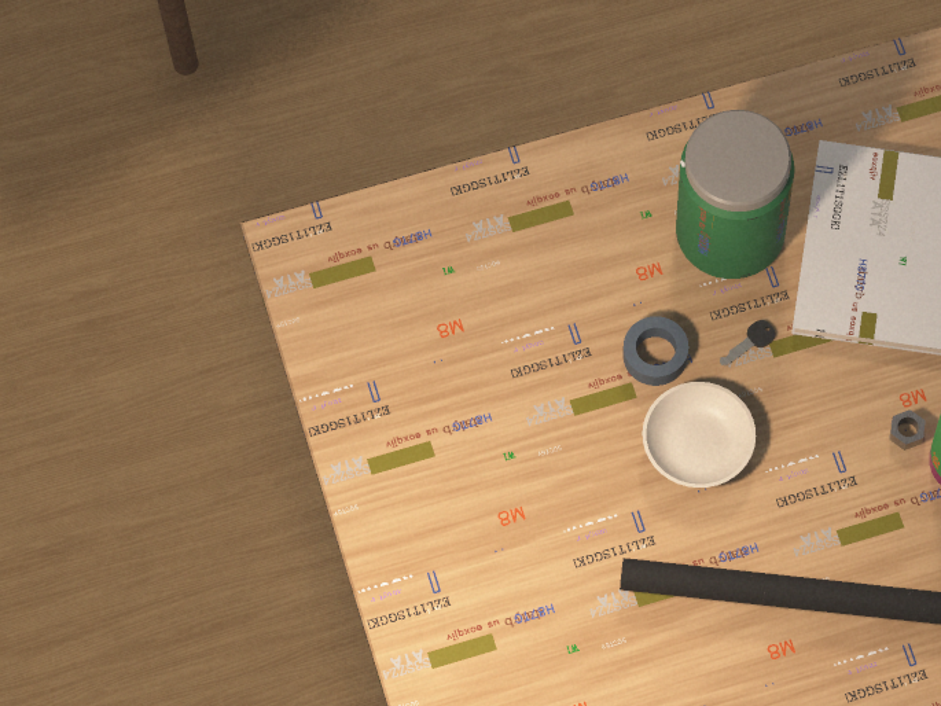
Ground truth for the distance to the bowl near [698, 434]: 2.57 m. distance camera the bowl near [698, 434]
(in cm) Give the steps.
Depth = 257.0 cm (from the question)
So the depth is 257.0 cm.
